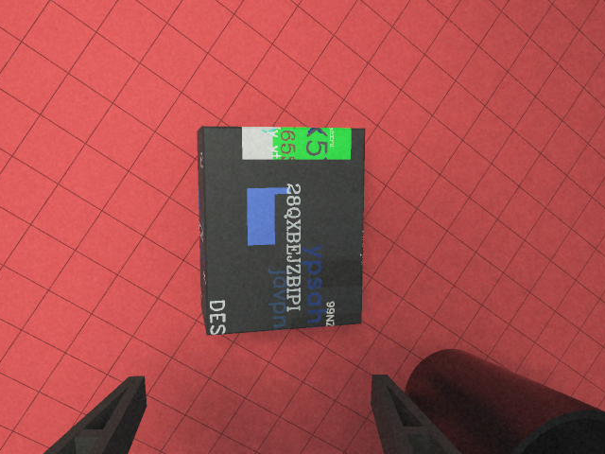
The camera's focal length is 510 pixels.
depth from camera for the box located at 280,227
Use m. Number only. 0.19
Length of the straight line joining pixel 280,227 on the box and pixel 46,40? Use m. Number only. 0.117
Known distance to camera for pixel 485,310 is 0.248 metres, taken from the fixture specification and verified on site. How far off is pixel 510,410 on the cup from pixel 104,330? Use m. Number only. 0.156
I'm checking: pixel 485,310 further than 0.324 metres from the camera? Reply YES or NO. NO
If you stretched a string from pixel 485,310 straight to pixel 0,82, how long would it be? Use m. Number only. 0.228
